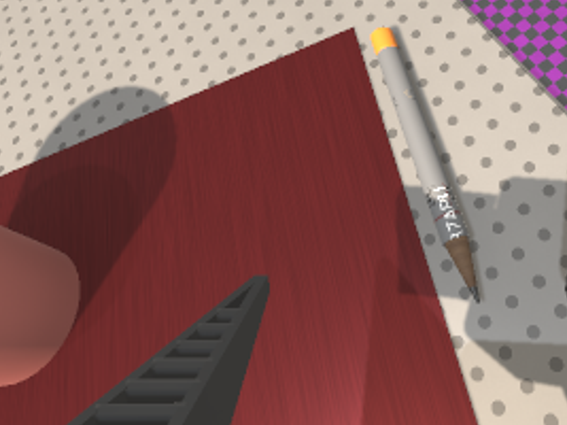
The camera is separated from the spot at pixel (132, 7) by 0.27 m.
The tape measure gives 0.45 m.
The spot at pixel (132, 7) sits 0.45 m from the camera.
